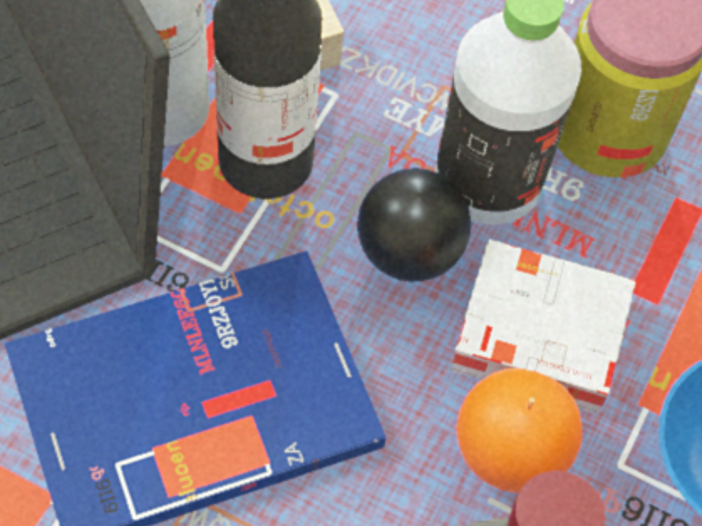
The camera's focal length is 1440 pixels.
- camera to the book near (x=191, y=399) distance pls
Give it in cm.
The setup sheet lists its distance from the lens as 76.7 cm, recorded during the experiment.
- 76.7 cm
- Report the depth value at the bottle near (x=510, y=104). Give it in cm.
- 74.9 cm
